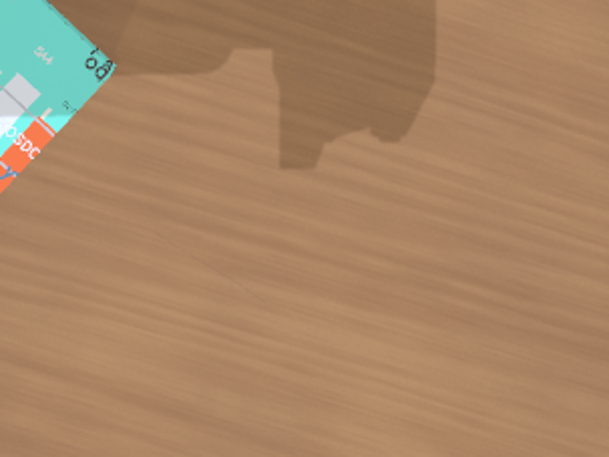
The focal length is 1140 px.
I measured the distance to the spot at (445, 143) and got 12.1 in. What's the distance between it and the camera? 12.1 in from the camera.
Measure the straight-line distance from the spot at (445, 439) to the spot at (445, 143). 3.1 in
